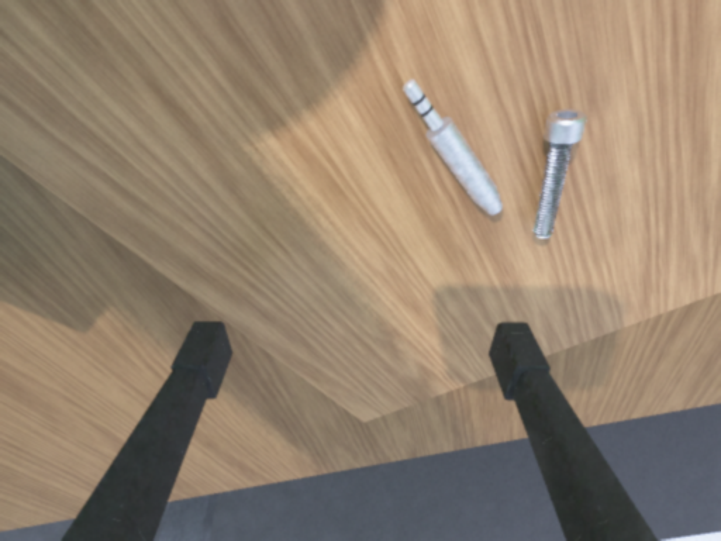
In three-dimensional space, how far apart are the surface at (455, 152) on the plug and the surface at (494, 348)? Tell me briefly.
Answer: ~6.7 centimetres
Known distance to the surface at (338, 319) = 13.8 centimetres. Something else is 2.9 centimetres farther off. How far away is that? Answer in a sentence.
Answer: Going by the figure you gave, it's 16.7 centimetres.
